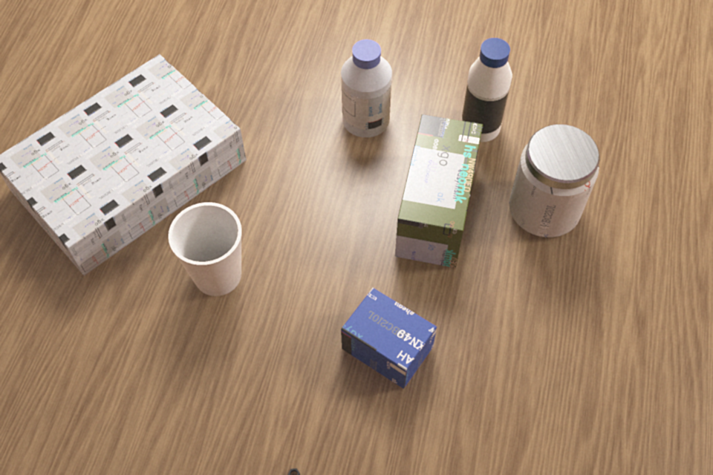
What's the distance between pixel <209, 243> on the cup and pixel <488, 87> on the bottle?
about 33.2 centimeters

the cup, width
about 6.8 centimeters

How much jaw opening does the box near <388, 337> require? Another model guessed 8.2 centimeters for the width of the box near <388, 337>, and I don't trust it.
about 8 centimeters

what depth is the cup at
about 87.7 centimeters

